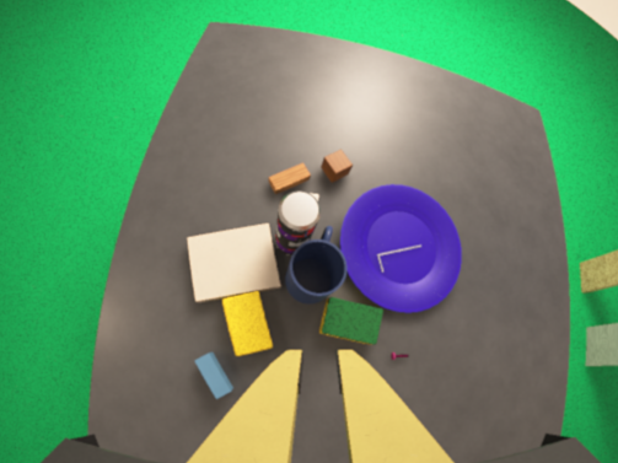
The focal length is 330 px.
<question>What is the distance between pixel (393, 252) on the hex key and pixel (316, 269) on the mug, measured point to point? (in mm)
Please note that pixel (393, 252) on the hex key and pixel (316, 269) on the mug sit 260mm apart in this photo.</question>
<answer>260</answer>
